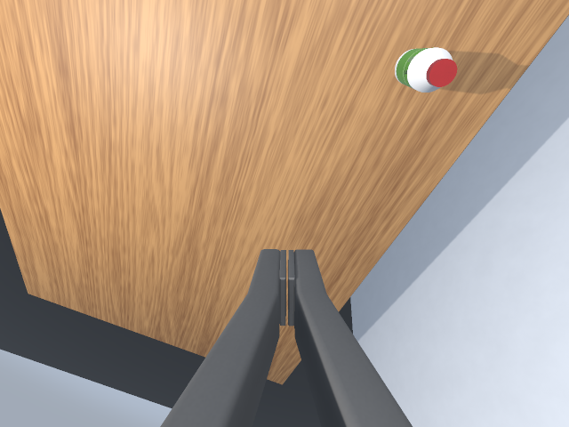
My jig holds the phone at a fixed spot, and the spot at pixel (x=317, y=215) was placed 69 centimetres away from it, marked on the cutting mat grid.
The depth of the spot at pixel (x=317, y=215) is 69 centimetres.
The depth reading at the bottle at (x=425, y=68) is 36.7 centimetres.
